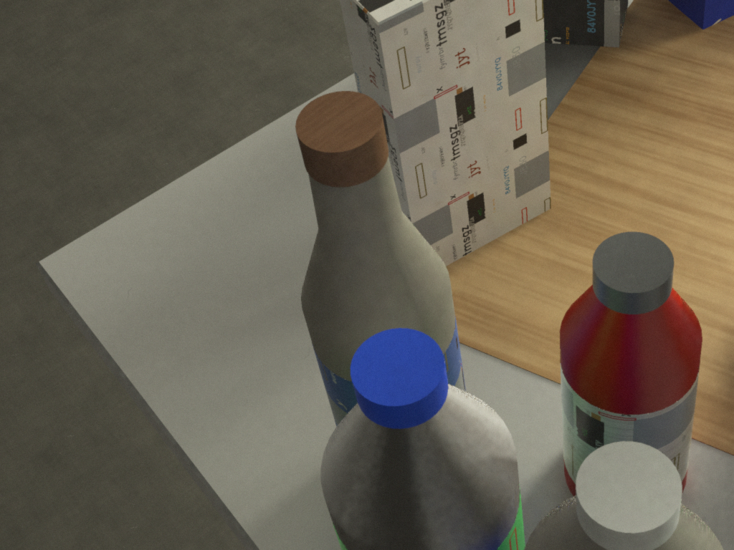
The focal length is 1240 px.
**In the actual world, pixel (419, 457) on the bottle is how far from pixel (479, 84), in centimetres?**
24.6 centimetres

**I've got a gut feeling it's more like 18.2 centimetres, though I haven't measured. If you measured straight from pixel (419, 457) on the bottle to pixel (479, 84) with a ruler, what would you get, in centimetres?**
24.6 centimetres

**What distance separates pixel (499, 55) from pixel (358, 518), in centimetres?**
25.9 centimetres

